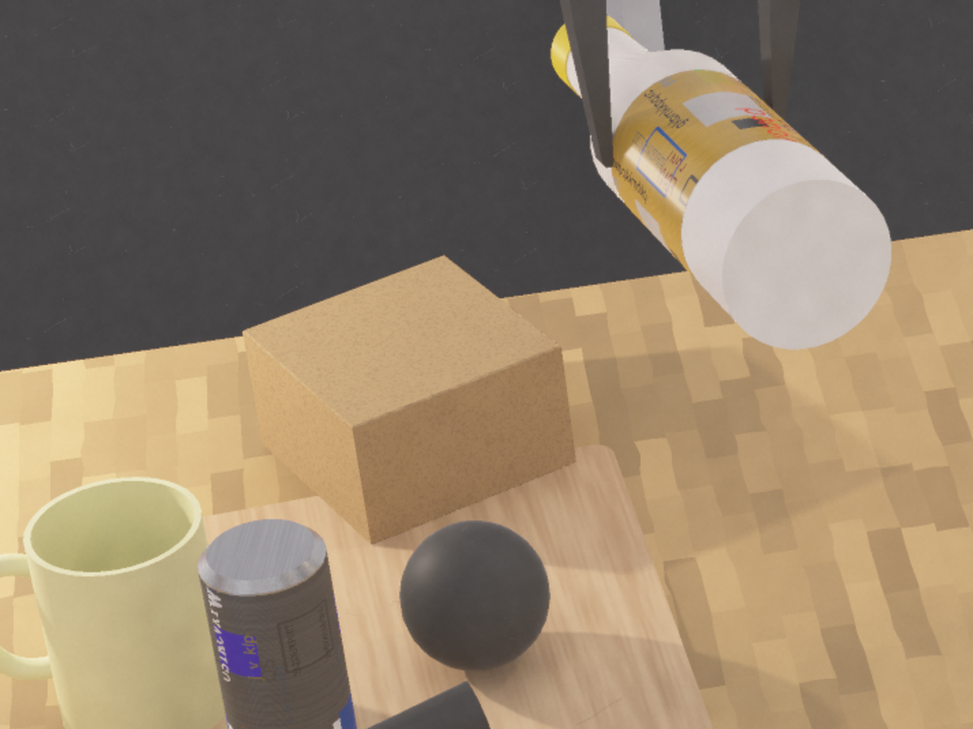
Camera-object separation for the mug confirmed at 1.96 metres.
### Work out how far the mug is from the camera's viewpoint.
1.96 metres

